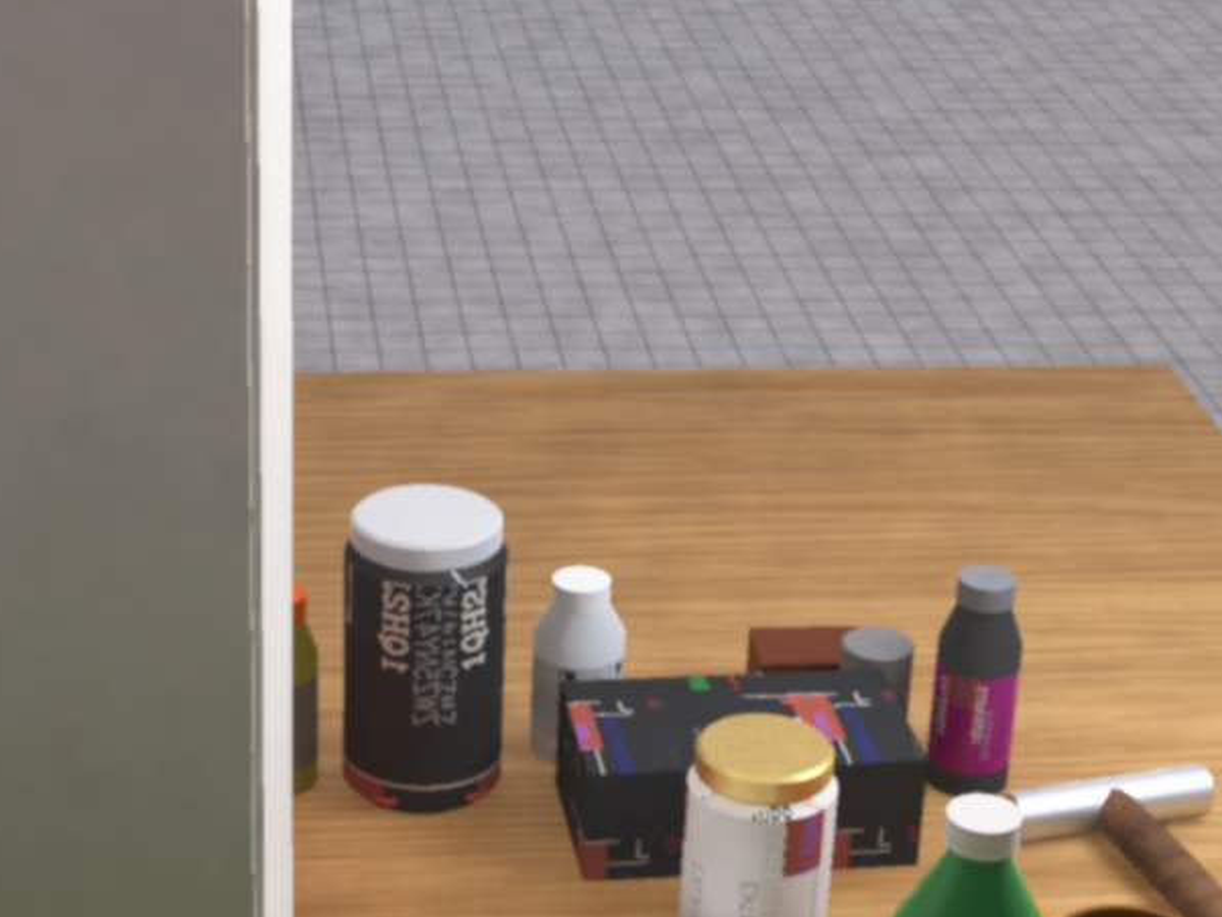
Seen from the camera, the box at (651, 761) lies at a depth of 1.45m.
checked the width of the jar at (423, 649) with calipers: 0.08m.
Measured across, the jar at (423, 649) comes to 0.08m.
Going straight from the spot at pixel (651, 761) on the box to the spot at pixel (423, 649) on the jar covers 0.13m.
